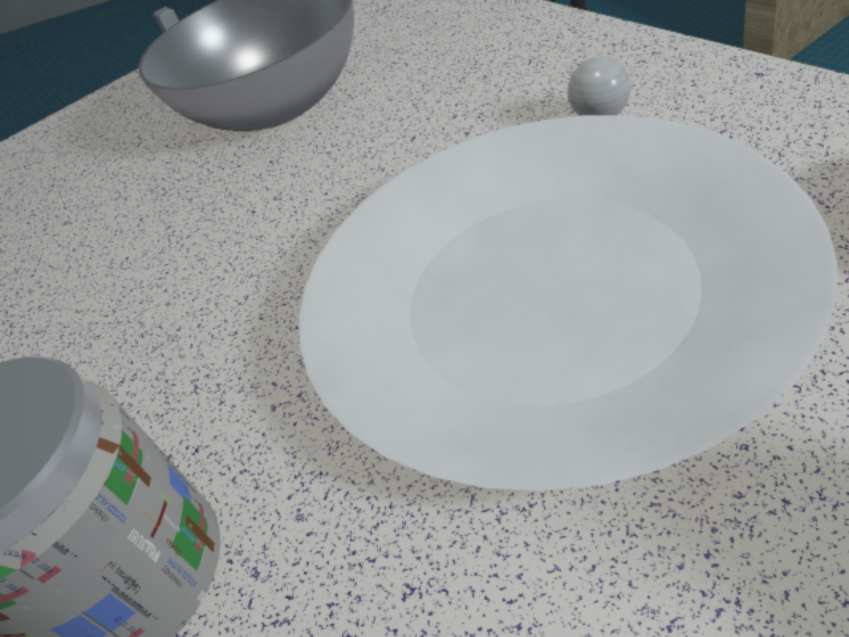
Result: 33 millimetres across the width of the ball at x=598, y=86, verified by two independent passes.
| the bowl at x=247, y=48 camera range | 555 millimetres |
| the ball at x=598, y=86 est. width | 33 millimetres |
